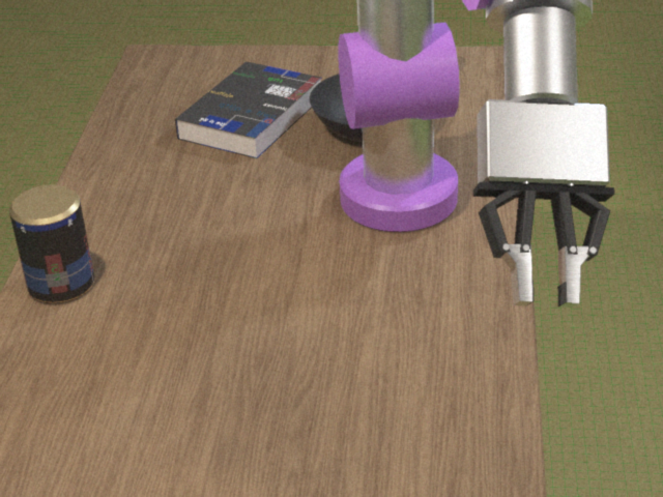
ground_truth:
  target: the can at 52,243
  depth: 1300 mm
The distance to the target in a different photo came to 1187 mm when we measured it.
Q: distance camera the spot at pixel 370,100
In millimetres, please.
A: 1341 mm
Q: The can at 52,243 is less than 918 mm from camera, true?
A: no
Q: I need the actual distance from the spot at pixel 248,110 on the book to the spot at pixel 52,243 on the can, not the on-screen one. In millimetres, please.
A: 414 mm
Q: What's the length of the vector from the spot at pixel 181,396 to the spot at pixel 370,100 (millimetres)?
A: 383 mm
